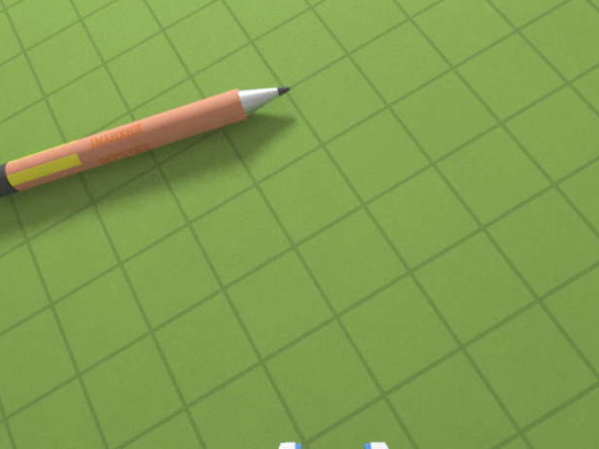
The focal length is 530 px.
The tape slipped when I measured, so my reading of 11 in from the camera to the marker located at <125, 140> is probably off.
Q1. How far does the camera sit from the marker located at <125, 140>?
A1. 9.3 in

